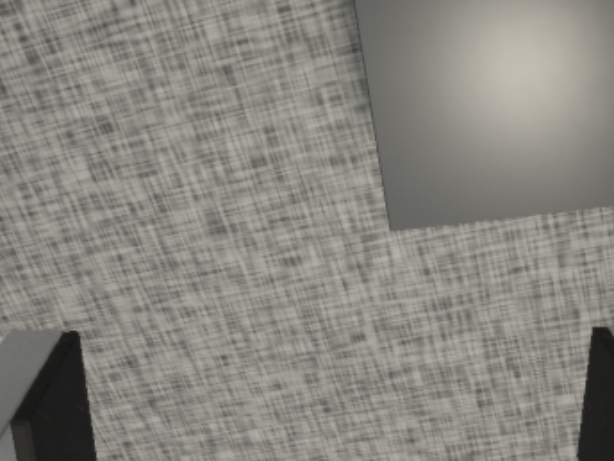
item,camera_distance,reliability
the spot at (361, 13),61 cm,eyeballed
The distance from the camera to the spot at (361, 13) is 29 cm.
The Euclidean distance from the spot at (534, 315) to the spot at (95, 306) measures 24 cm.
